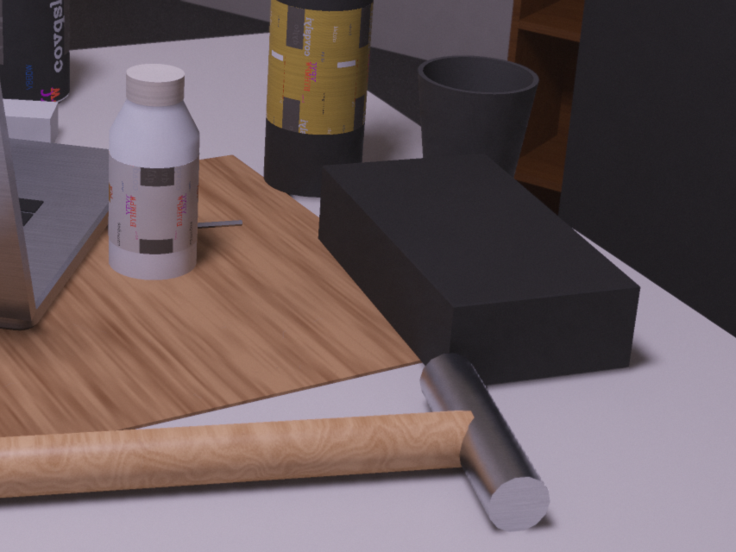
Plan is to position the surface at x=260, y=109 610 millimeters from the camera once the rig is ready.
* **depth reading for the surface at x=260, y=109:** 1169 millimeters.
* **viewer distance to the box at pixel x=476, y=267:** 839 millimeters.
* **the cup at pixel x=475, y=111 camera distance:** 986 millimeters.
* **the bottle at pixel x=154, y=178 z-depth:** 883 millimeters.
